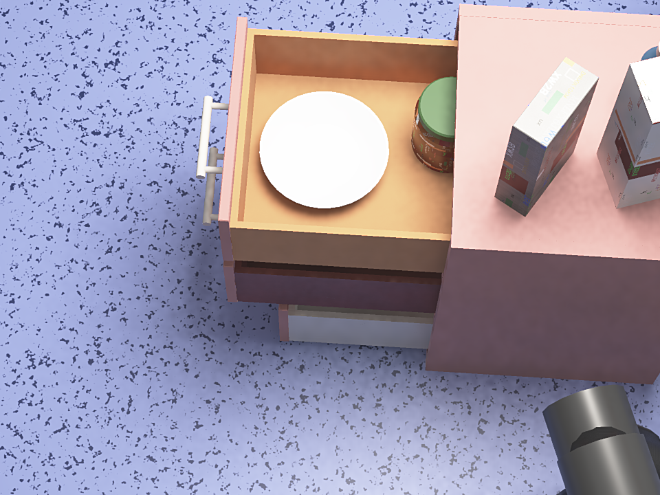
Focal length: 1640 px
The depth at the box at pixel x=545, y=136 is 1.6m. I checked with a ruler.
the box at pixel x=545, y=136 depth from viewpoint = 1.6m
